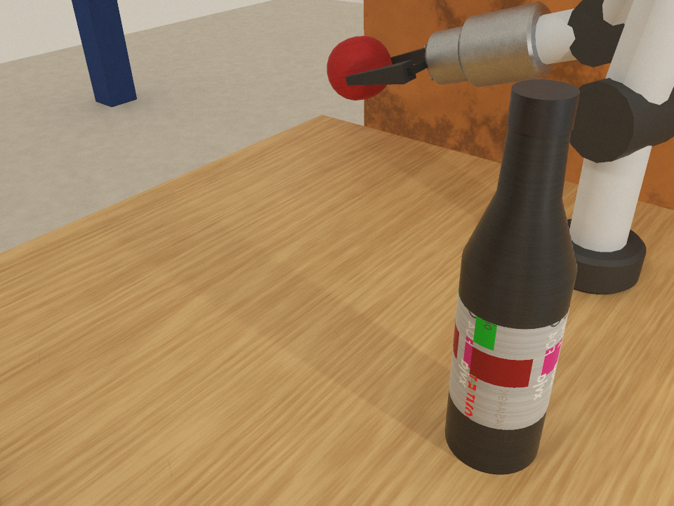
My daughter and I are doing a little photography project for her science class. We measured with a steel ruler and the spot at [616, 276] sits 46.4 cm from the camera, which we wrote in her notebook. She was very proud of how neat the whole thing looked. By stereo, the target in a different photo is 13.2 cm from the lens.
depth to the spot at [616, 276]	46.4 cm
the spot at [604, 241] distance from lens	46.6 cm
